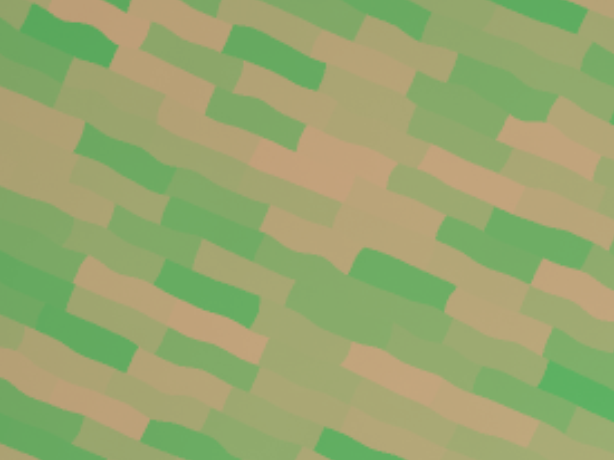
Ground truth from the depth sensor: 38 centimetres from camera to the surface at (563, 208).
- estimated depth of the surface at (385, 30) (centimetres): 37
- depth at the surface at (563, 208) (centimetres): 38
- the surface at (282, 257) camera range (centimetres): 37
